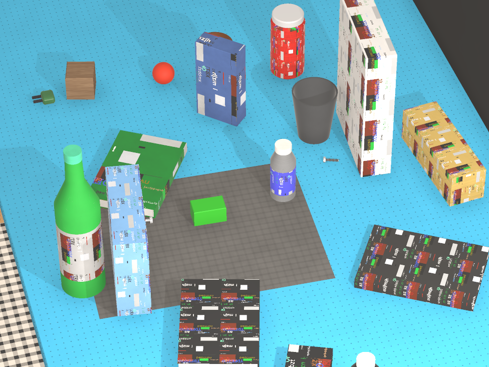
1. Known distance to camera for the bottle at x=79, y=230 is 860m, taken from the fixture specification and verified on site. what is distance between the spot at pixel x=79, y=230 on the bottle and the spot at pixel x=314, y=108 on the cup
Around 0.56m, point to point.
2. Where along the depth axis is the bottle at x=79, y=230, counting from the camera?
It looks closer to 3.23m, so I'd double-check that 860m.
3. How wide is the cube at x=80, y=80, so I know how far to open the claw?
Just about 0.06m.
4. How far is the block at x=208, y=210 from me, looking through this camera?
Estimated at 3.46m.
